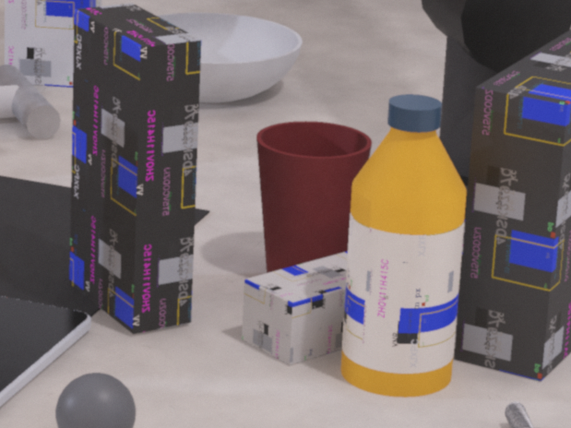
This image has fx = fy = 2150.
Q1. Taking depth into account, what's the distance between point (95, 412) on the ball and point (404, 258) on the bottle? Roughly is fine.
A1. Around 20 cm.

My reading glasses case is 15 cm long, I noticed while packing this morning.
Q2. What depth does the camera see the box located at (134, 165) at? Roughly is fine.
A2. Around 126 cm.

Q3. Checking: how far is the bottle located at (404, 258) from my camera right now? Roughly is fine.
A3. Around 120 cm.

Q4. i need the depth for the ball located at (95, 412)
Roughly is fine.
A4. Around 113 cm.

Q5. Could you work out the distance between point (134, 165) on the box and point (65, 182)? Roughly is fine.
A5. Around 29 cm.

